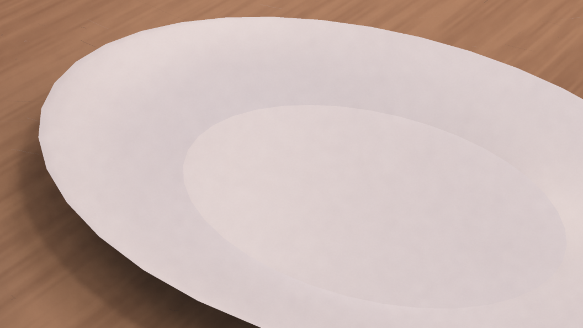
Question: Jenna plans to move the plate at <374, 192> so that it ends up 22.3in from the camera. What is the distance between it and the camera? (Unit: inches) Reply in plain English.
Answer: Somewhere near 22.7in.

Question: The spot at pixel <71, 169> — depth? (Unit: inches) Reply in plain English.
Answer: I'd say 20.8in.

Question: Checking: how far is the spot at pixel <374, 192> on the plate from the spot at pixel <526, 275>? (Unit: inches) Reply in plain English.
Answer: Just about 2.4in.

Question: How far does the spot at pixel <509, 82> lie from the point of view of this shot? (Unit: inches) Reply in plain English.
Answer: Roughly 25.6in.

